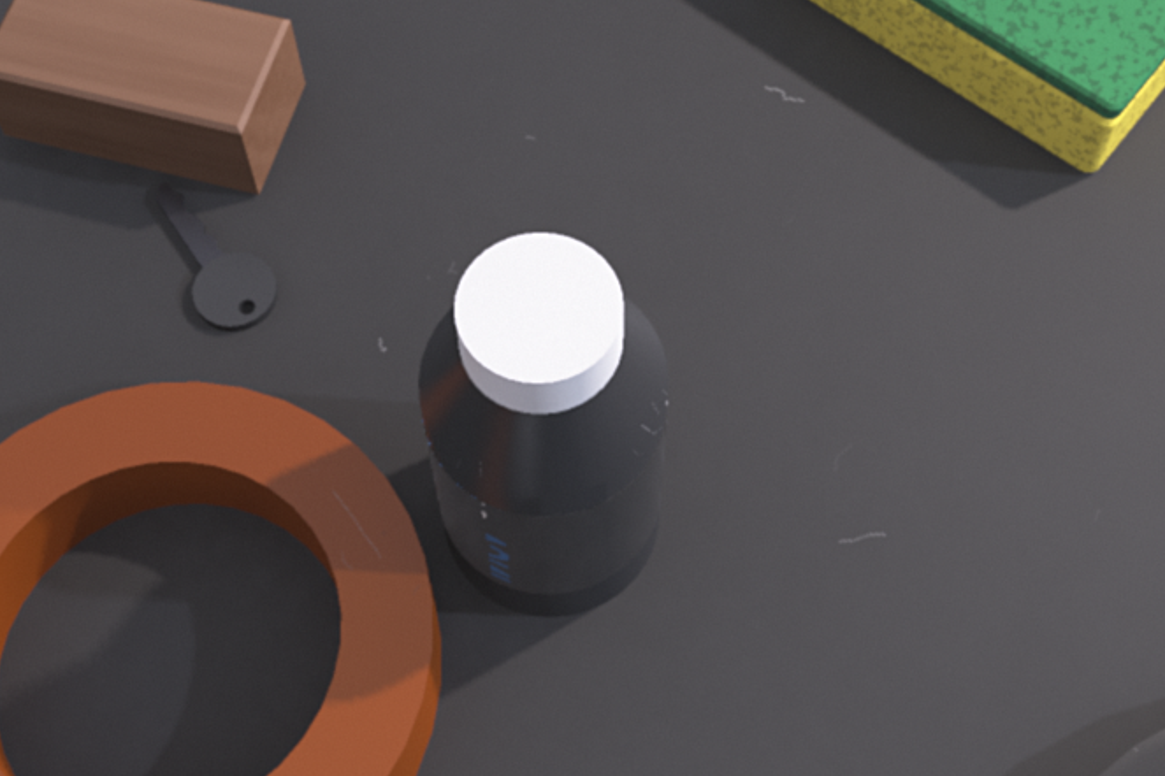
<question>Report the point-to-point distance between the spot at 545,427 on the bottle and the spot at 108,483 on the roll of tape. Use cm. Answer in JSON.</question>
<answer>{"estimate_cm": 11.5}</answer>
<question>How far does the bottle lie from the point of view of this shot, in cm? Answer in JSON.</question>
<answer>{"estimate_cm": 35.3}</answer>
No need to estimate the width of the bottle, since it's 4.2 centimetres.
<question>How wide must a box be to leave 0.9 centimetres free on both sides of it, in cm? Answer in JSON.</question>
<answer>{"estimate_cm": 6}</answer>
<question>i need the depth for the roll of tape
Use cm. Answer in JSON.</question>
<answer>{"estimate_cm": 38.5}</answer>
